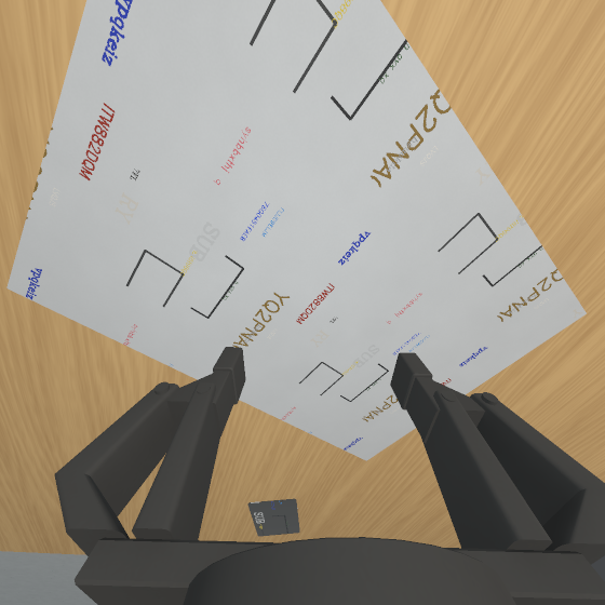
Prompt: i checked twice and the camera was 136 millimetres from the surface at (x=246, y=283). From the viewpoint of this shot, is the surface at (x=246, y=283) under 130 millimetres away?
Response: No.

